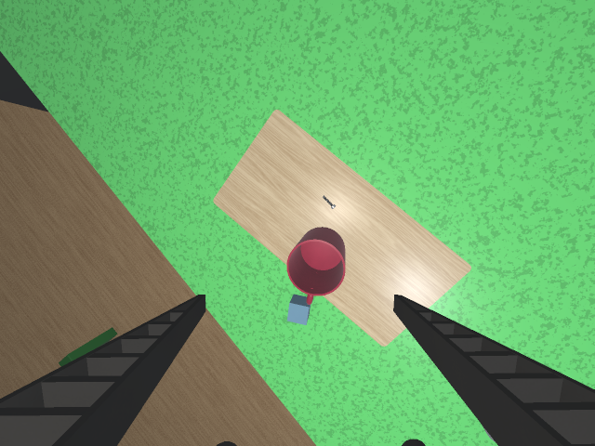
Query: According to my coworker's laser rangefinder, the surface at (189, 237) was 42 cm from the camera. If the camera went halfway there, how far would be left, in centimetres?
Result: 21 cm
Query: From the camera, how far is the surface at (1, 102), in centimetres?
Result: 133.6 cm
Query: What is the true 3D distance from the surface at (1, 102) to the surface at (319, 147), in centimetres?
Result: 202.8 cm
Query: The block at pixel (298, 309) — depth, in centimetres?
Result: 36.7 cm
